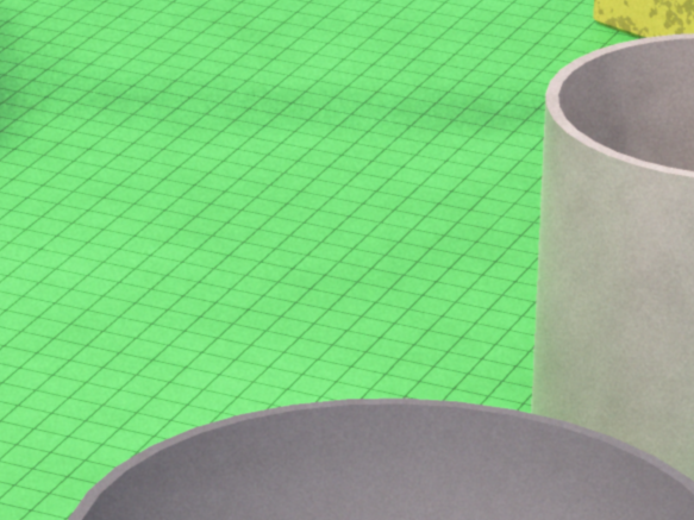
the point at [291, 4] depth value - 129.3 cm
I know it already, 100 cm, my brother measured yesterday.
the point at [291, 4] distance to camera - 100 cm
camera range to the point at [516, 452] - 73.5 cm
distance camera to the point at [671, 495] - 71.5 cm
